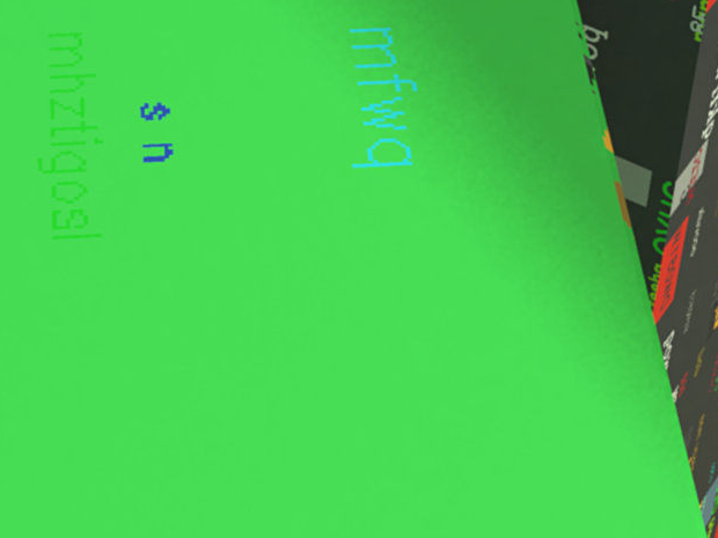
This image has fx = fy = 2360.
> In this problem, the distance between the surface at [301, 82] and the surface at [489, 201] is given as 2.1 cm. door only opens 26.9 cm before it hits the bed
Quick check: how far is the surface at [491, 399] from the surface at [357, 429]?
approx. 1.1 cm
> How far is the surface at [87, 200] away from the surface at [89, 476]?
approx. 2.8 cm
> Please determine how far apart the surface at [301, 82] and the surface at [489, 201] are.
2.1 cm
